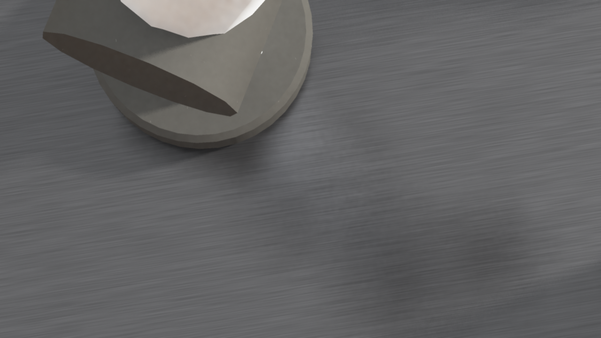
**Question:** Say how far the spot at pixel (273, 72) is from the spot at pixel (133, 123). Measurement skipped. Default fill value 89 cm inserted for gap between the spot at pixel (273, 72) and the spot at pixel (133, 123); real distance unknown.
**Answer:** The distance is about 9.2 cm.

